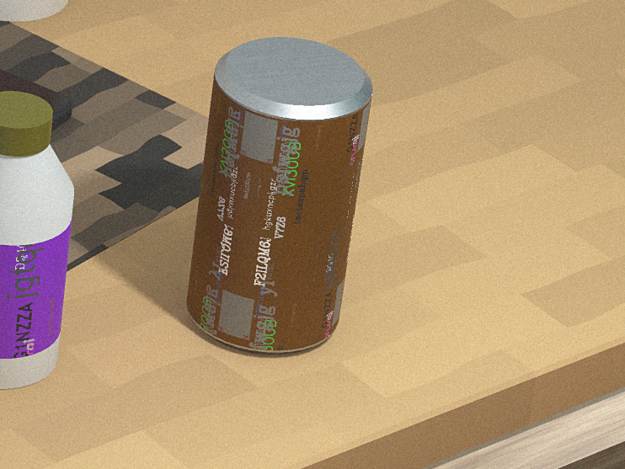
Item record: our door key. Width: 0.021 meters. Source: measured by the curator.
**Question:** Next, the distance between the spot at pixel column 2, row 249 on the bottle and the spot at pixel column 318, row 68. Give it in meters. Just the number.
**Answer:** 0.16

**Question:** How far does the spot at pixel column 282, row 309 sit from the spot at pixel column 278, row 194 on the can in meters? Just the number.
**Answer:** 0.06

